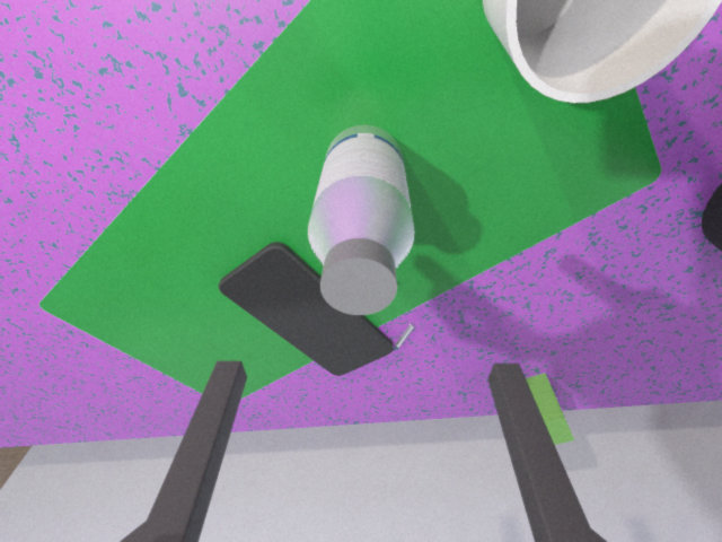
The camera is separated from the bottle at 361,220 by 146 mm.
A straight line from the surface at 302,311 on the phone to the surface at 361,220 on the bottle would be 179 mm long.
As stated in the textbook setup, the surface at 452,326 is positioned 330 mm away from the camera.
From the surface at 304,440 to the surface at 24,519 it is 490 mm.
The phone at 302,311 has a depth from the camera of 309 mm.
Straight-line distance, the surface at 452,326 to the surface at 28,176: 343 mm.
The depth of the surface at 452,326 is 330 mm.
